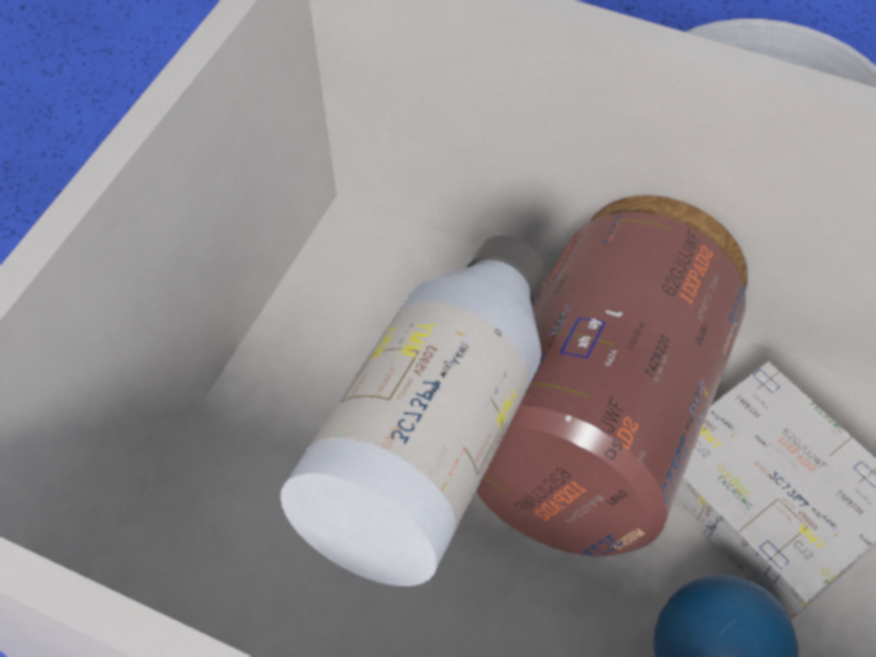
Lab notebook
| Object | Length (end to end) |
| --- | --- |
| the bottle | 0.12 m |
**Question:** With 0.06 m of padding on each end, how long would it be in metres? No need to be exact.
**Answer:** 0.24

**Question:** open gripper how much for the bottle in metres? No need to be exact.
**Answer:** 0.05

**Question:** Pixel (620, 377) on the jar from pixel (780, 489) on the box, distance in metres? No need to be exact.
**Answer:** 0.1

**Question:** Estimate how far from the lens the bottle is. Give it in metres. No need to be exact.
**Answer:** 0.29

